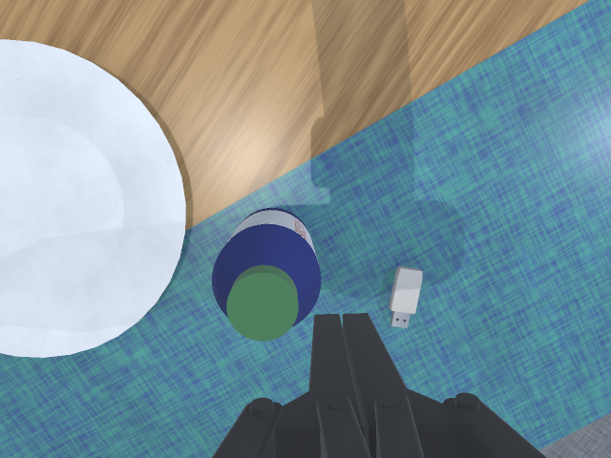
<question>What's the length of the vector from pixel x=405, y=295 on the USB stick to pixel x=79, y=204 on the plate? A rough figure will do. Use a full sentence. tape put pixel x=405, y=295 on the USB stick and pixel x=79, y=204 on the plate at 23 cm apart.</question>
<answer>As the crow flies, pixel x=405, y=295 on the USB stick to pixel x=79, y=204 on the plate is 23 cm.</answer>
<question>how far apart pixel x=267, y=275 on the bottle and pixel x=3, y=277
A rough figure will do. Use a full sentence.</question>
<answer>The segment joining pixel x=267, y=275 on the bottle and pixel x=3, y=277 has a length of 22 cm.</answer>
